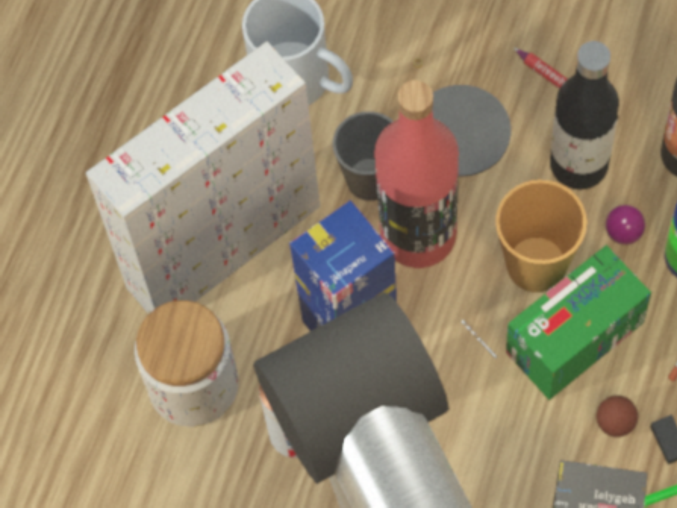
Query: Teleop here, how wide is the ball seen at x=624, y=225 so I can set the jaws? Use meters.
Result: approx. 0.04 m
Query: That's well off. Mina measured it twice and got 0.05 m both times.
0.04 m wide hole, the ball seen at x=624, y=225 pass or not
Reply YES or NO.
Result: NO
